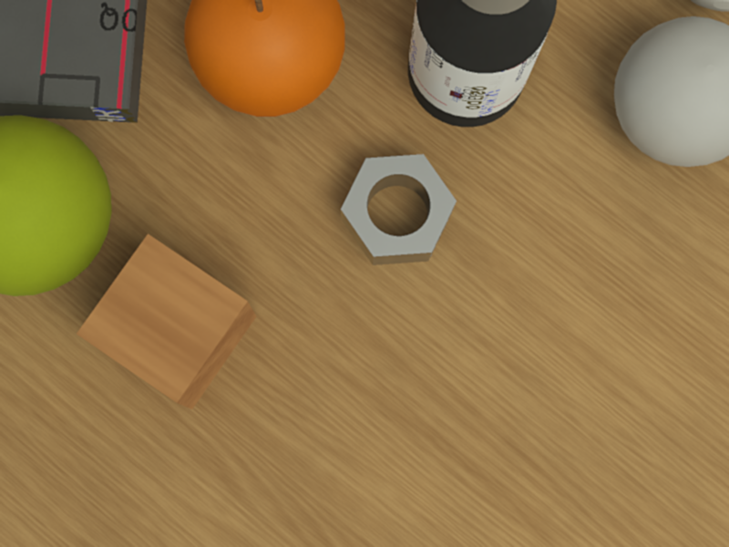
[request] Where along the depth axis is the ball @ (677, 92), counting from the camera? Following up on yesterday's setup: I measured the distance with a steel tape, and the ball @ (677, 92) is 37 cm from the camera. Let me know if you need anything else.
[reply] 37 cm.
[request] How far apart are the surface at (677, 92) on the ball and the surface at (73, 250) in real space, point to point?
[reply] Around 18.2 cm.
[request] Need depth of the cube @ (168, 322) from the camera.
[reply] Around 36.5 cm.
